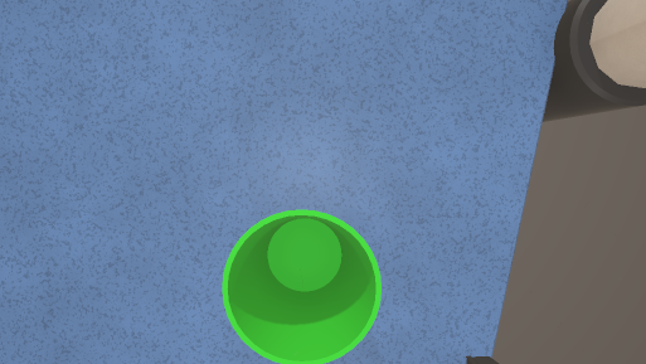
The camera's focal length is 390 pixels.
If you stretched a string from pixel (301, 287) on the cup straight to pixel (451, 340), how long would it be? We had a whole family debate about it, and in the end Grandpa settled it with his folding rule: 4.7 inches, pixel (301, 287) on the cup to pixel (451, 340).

4.7 inches

